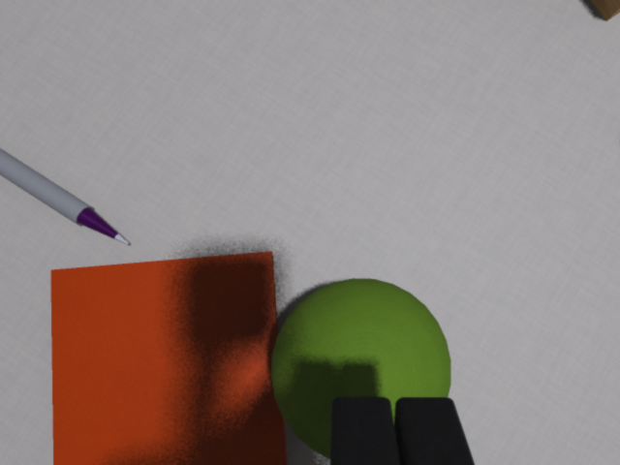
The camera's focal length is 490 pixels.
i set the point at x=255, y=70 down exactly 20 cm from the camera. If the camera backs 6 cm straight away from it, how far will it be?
26 cm

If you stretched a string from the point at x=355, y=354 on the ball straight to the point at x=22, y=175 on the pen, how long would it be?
approx. 14.4 cm

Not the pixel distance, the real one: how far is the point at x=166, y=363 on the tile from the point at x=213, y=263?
approx. 4 cm

